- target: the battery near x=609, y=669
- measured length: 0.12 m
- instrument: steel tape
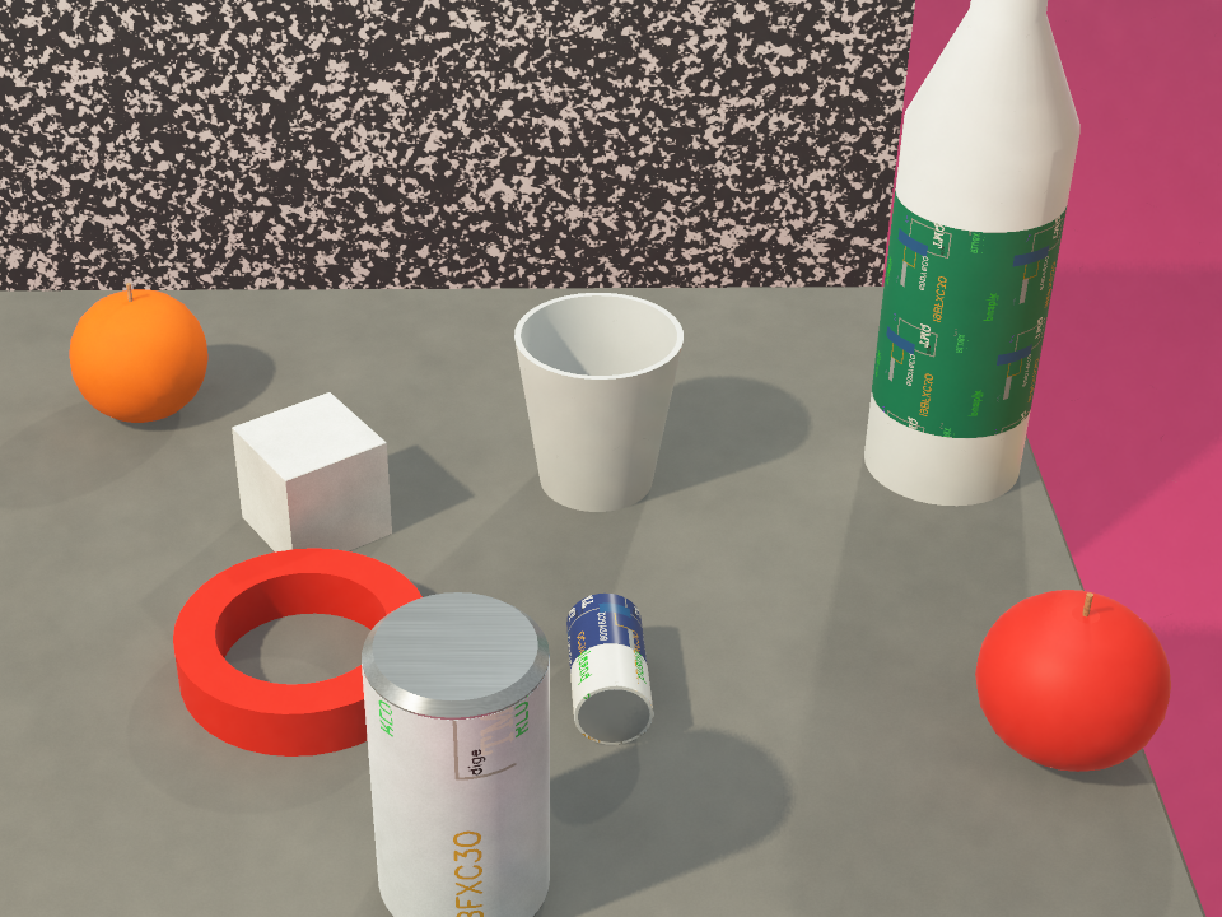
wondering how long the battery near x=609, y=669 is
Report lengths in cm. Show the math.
Physical size ≈ 12.0 cm (your figure)
There's nothing to calculate: the length is 12.0 cm.
